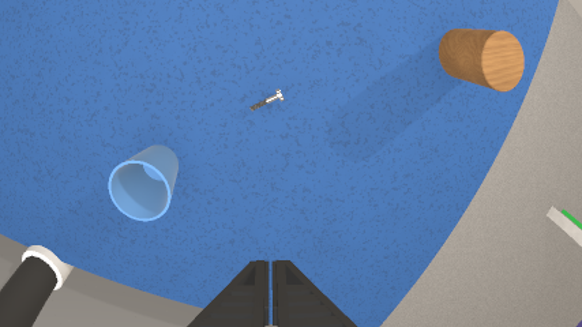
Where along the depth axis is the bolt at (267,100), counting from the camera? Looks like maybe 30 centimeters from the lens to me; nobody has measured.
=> Roughly 33.3 centimeters
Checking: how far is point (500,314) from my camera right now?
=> Roughly 187.1 centimeters
